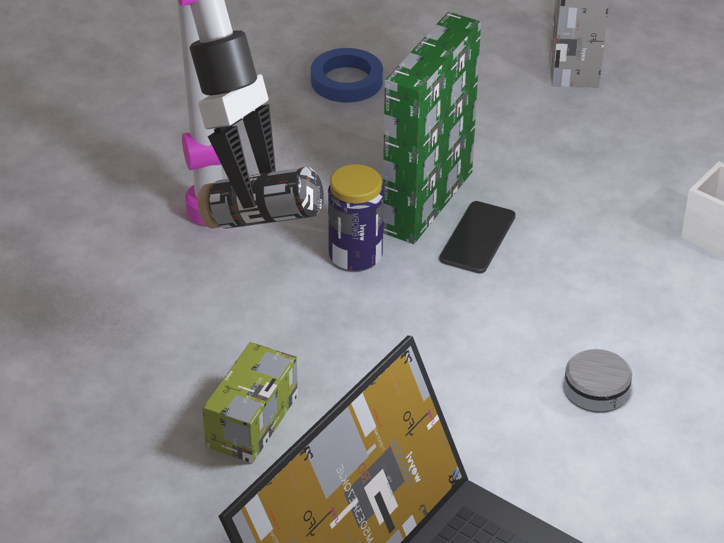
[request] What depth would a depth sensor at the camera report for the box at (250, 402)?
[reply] 2.15m
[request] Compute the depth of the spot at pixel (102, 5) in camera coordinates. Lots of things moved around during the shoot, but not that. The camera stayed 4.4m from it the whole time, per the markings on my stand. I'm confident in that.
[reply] 4.4m
